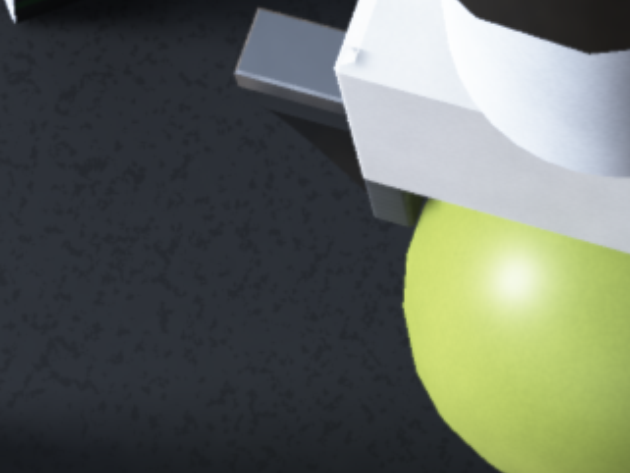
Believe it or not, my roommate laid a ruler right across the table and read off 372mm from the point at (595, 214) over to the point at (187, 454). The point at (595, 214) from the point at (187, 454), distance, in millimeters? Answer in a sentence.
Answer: It's 372mm, as stated.
